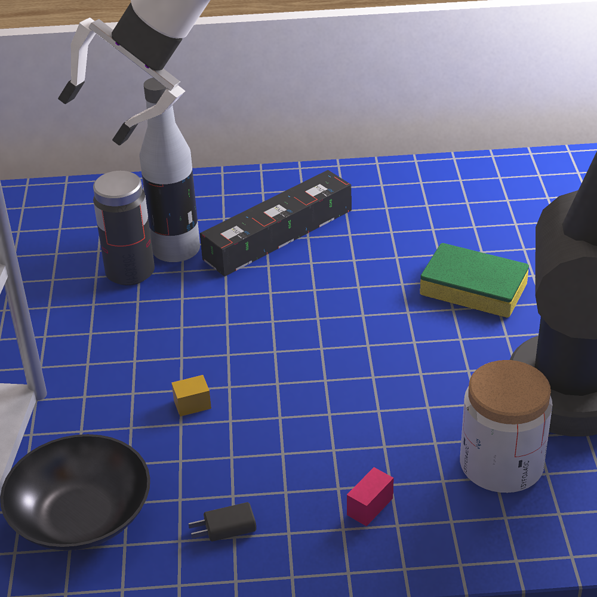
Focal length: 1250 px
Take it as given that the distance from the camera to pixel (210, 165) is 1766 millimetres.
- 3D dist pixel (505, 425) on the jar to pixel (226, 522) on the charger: 279 millimetres
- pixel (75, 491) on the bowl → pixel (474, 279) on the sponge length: 514 millimetres
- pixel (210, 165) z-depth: 1766 millimetres
